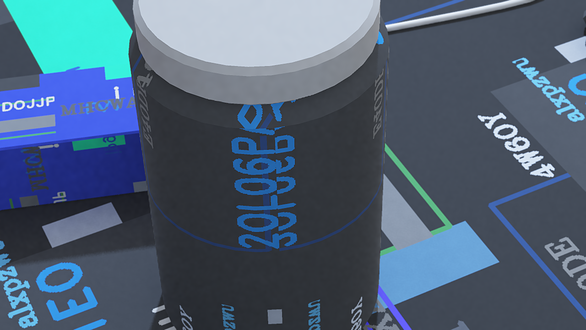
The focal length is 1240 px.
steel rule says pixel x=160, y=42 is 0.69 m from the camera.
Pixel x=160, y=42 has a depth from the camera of 0.69 m.
